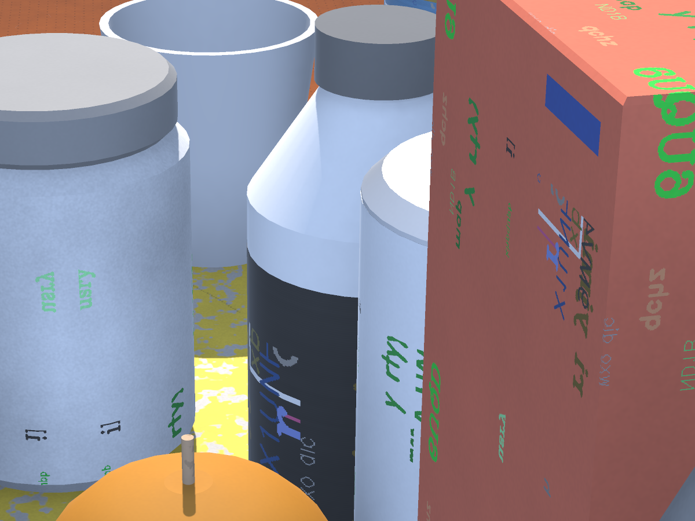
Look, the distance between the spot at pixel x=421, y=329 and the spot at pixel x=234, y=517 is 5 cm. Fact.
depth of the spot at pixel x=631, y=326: 21 cm
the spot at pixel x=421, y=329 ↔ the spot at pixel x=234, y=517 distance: 5 cm
